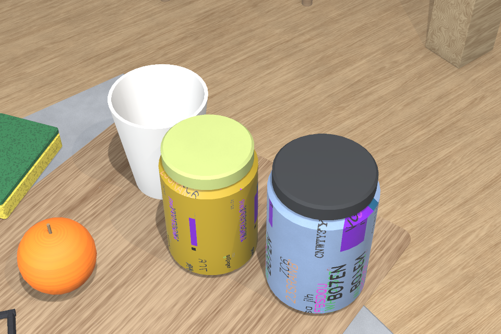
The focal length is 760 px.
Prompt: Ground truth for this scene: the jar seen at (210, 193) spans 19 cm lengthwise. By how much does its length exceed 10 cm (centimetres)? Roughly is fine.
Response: 9 cm.

